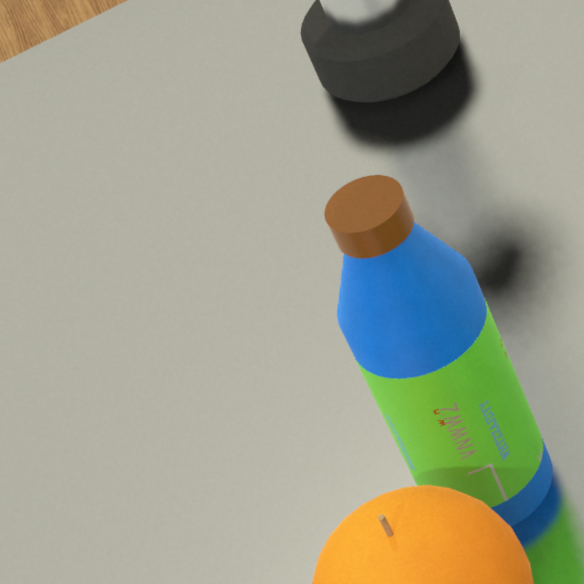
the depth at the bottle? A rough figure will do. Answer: Around 0.75 metres.
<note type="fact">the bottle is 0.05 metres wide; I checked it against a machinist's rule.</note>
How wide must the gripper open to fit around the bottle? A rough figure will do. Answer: 0.05 metres, going by the figure you gave.
